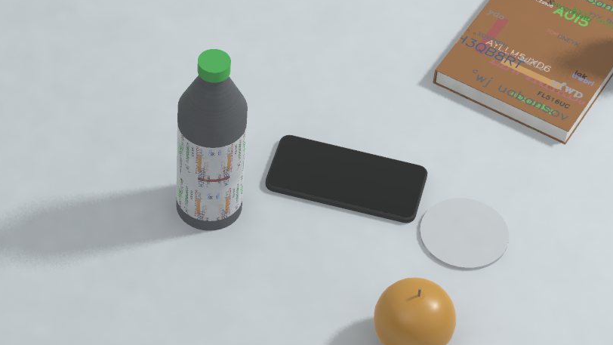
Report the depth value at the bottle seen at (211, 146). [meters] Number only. 1.77
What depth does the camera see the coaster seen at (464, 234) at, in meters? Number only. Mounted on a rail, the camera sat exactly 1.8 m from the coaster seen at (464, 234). 1.8
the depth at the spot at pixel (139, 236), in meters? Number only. 1.78
